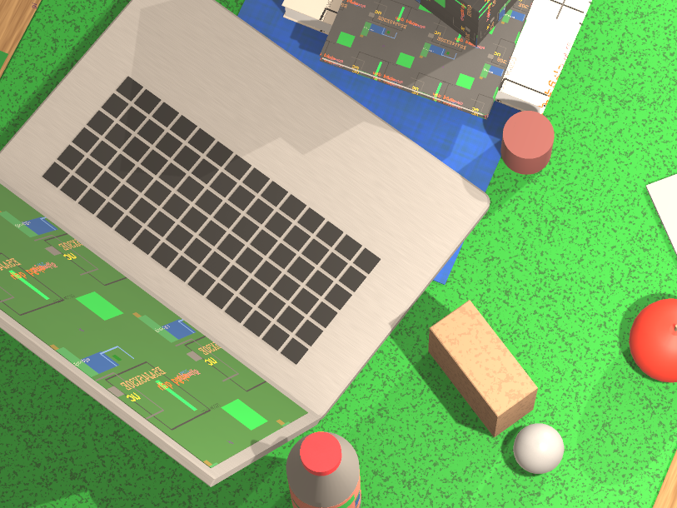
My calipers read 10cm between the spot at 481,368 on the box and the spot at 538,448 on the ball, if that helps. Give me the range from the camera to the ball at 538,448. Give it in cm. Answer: 242cm.
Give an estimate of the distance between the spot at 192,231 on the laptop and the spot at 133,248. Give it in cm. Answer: 6cm.
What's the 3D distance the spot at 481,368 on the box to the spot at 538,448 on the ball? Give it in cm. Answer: 10cm.
